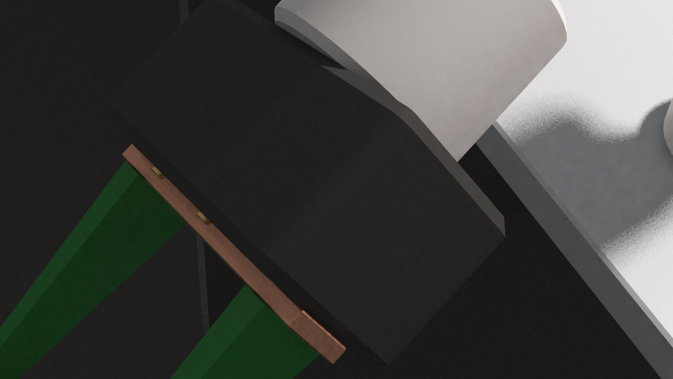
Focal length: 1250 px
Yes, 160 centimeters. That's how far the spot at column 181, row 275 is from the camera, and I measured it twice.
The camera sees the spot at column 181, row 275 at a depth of 160 centimeters.
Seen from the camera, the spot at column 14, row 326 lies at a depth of 41.8 centimeters.
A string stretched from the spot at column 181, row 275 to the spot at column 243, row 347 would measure 126.7 centimeters.
